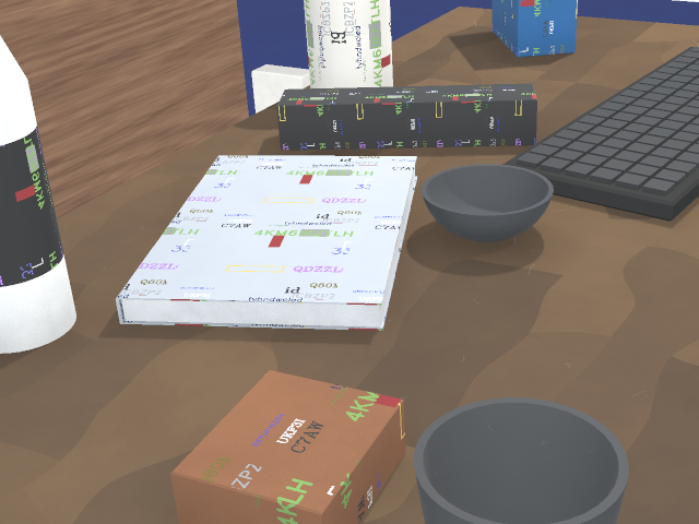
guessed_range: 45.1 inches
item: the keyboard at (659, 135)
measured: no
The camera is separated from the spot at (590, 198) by 26.7 inches.
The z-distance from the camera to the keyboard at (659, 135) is 29.2 inches.
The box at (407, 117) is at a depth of 30.8 inches.
